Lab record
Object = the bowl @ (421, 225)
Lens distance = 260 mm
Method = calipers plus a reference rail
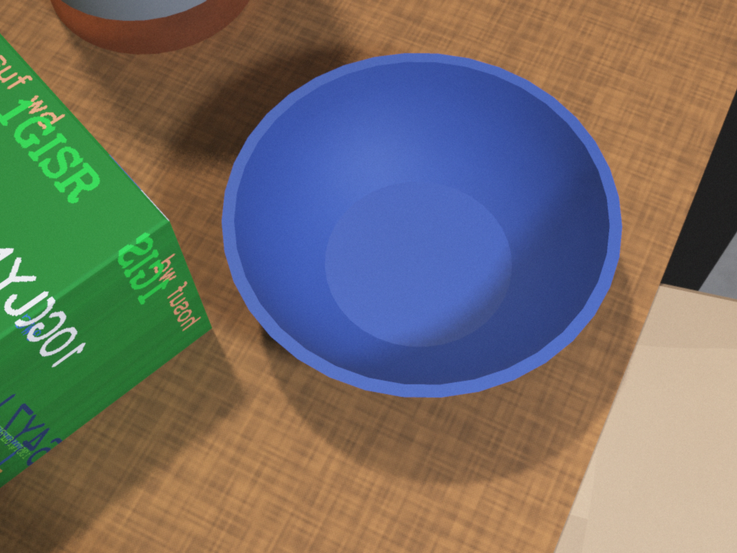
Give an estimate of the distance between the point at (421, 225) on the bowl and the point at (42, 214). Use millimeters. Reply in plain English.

I get 101 mm.

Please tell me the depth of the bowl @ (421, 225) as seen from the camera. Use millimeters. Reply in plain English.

260 mm from the camera.

